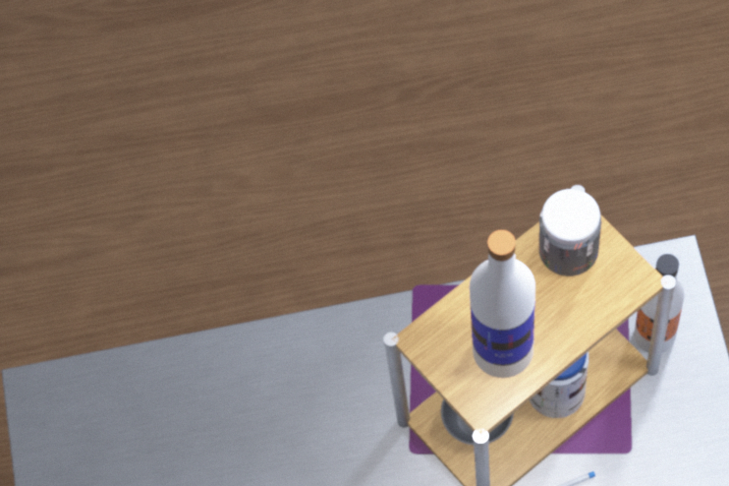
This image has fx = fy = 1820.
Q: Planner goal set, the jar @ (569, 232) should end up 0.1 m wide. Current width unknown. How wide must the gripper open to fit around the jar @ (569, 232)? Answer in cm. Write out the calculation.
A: Distance ≈ 223.0 cm
Endpoints: (540, 231), (600, 233)
Apparent size = √((600 - 540)² + (233 - 231)²) = 60 px
True size = distance × apparent size / focal length = 223.0 × 60 / 1820 = 7.4 cm
